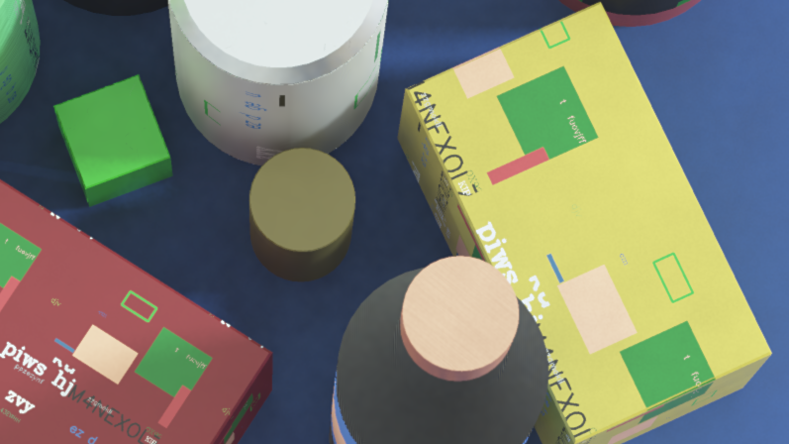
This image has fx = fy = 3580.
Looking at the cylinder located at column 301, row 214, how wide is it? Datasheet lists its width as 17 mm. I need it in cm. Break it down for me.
Physical size = 1.7 cm (from the question)
So the width is 1.7 cm.
